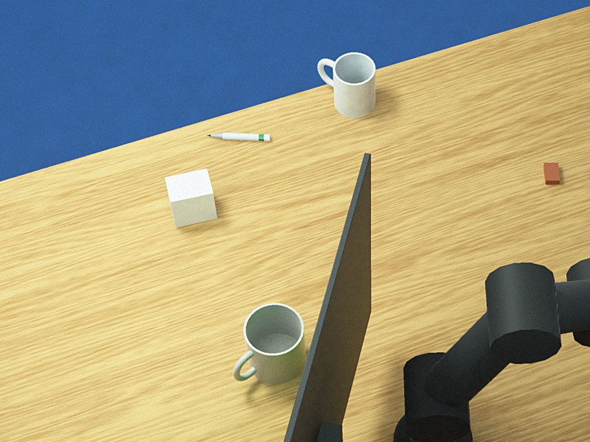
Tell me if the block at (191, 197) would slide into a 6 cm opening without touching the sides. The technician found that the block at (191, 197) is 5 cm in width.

Yes.

